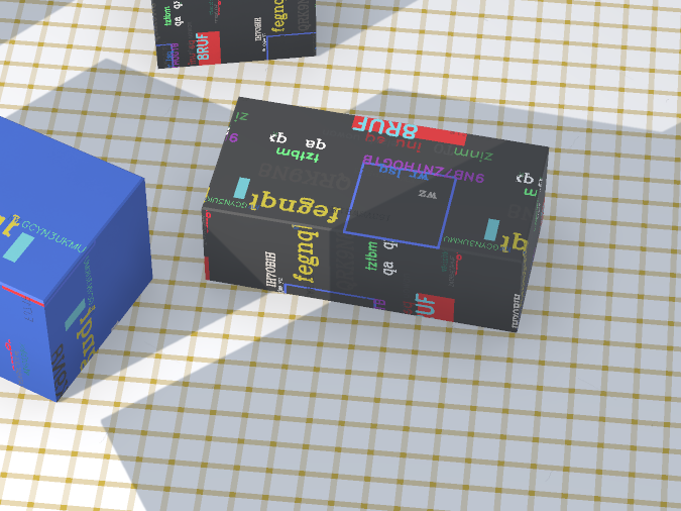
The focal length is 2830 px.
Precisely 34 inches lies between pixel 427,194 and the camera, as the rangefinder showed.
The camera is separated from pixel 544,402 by 34 inches.
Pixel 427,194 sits 34 inches from the camera.
